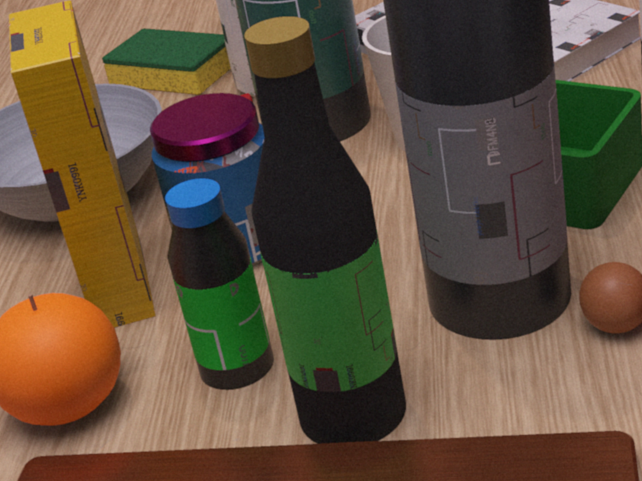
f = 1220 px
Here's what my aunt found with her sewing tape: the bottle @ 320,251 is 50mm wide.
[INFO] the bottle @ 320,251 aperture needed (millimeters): 50
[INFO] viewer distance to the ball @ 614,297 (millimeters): 585
